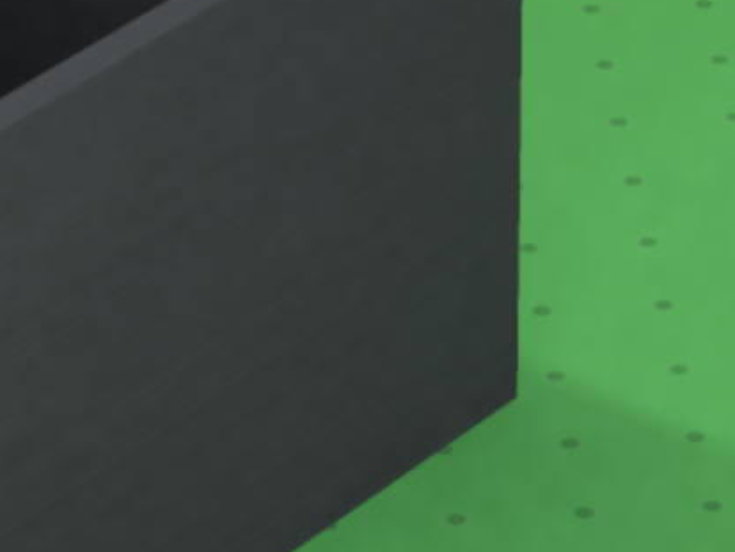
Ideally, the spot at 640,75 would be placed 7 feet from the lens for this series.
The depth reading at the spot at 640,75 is 7.9 feet.
